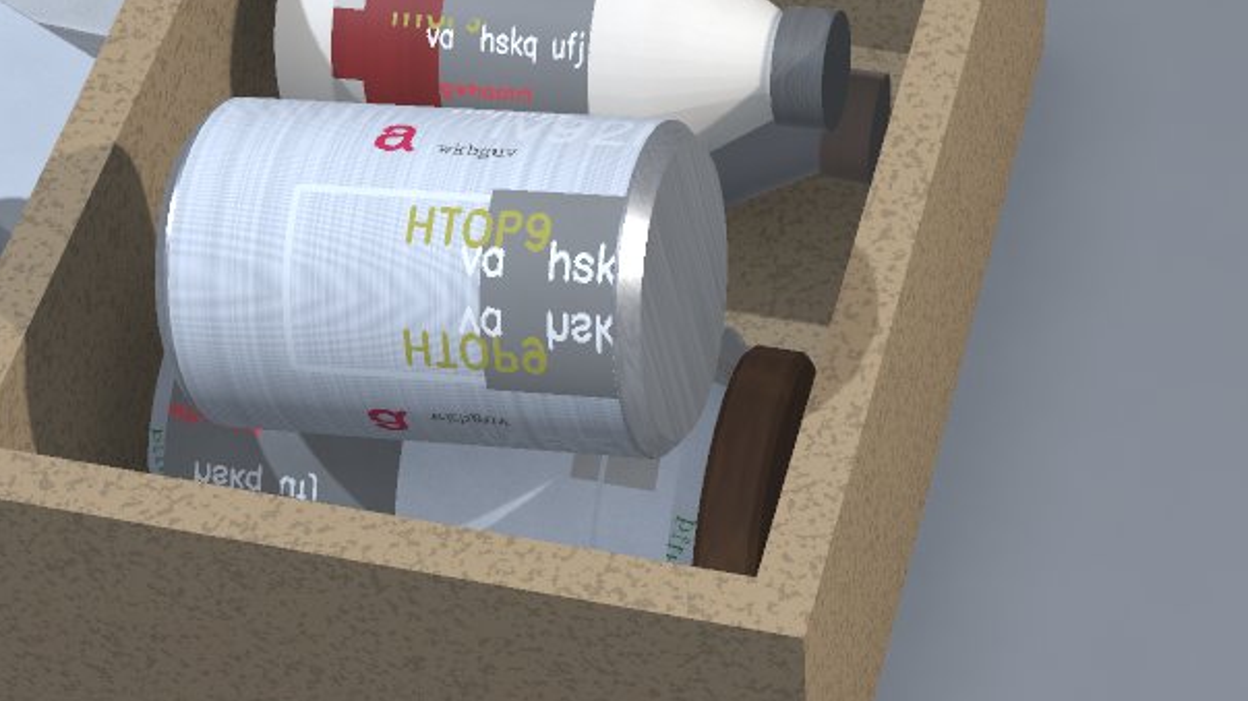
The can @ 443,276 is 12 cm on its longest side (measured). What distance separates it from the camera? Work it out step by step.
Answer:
True size ≈ 12.0 cm (as stated)
Endpoints: (155, 262), (725, 292)
Apparent size = √((725 - 155)² + (292 - 262)²) = 571 px
Focal length ≈ 3610 px
Depth = focal length · true size / apparent size = 3610 · 12.0 / 571 = 75.9 cm
